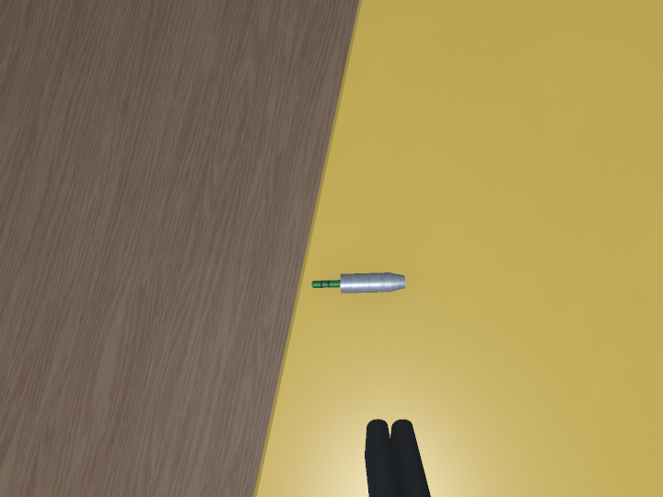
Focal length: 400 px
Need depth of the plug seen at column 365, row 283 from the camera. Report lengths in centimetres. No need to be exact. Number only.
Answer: 19
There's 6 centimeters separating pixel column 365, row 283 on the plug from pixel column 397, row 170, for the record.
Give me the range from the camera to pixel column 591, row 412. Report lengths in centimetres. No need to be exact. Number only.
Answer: 18
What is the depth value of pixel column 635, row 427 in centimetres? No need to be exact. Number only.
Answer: 17
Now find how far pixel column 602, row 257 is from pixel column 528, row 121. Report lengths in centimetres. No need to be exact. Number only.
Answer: 7
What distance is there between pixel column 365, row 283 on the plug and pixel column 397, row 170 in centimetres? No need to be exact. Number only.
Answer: 6
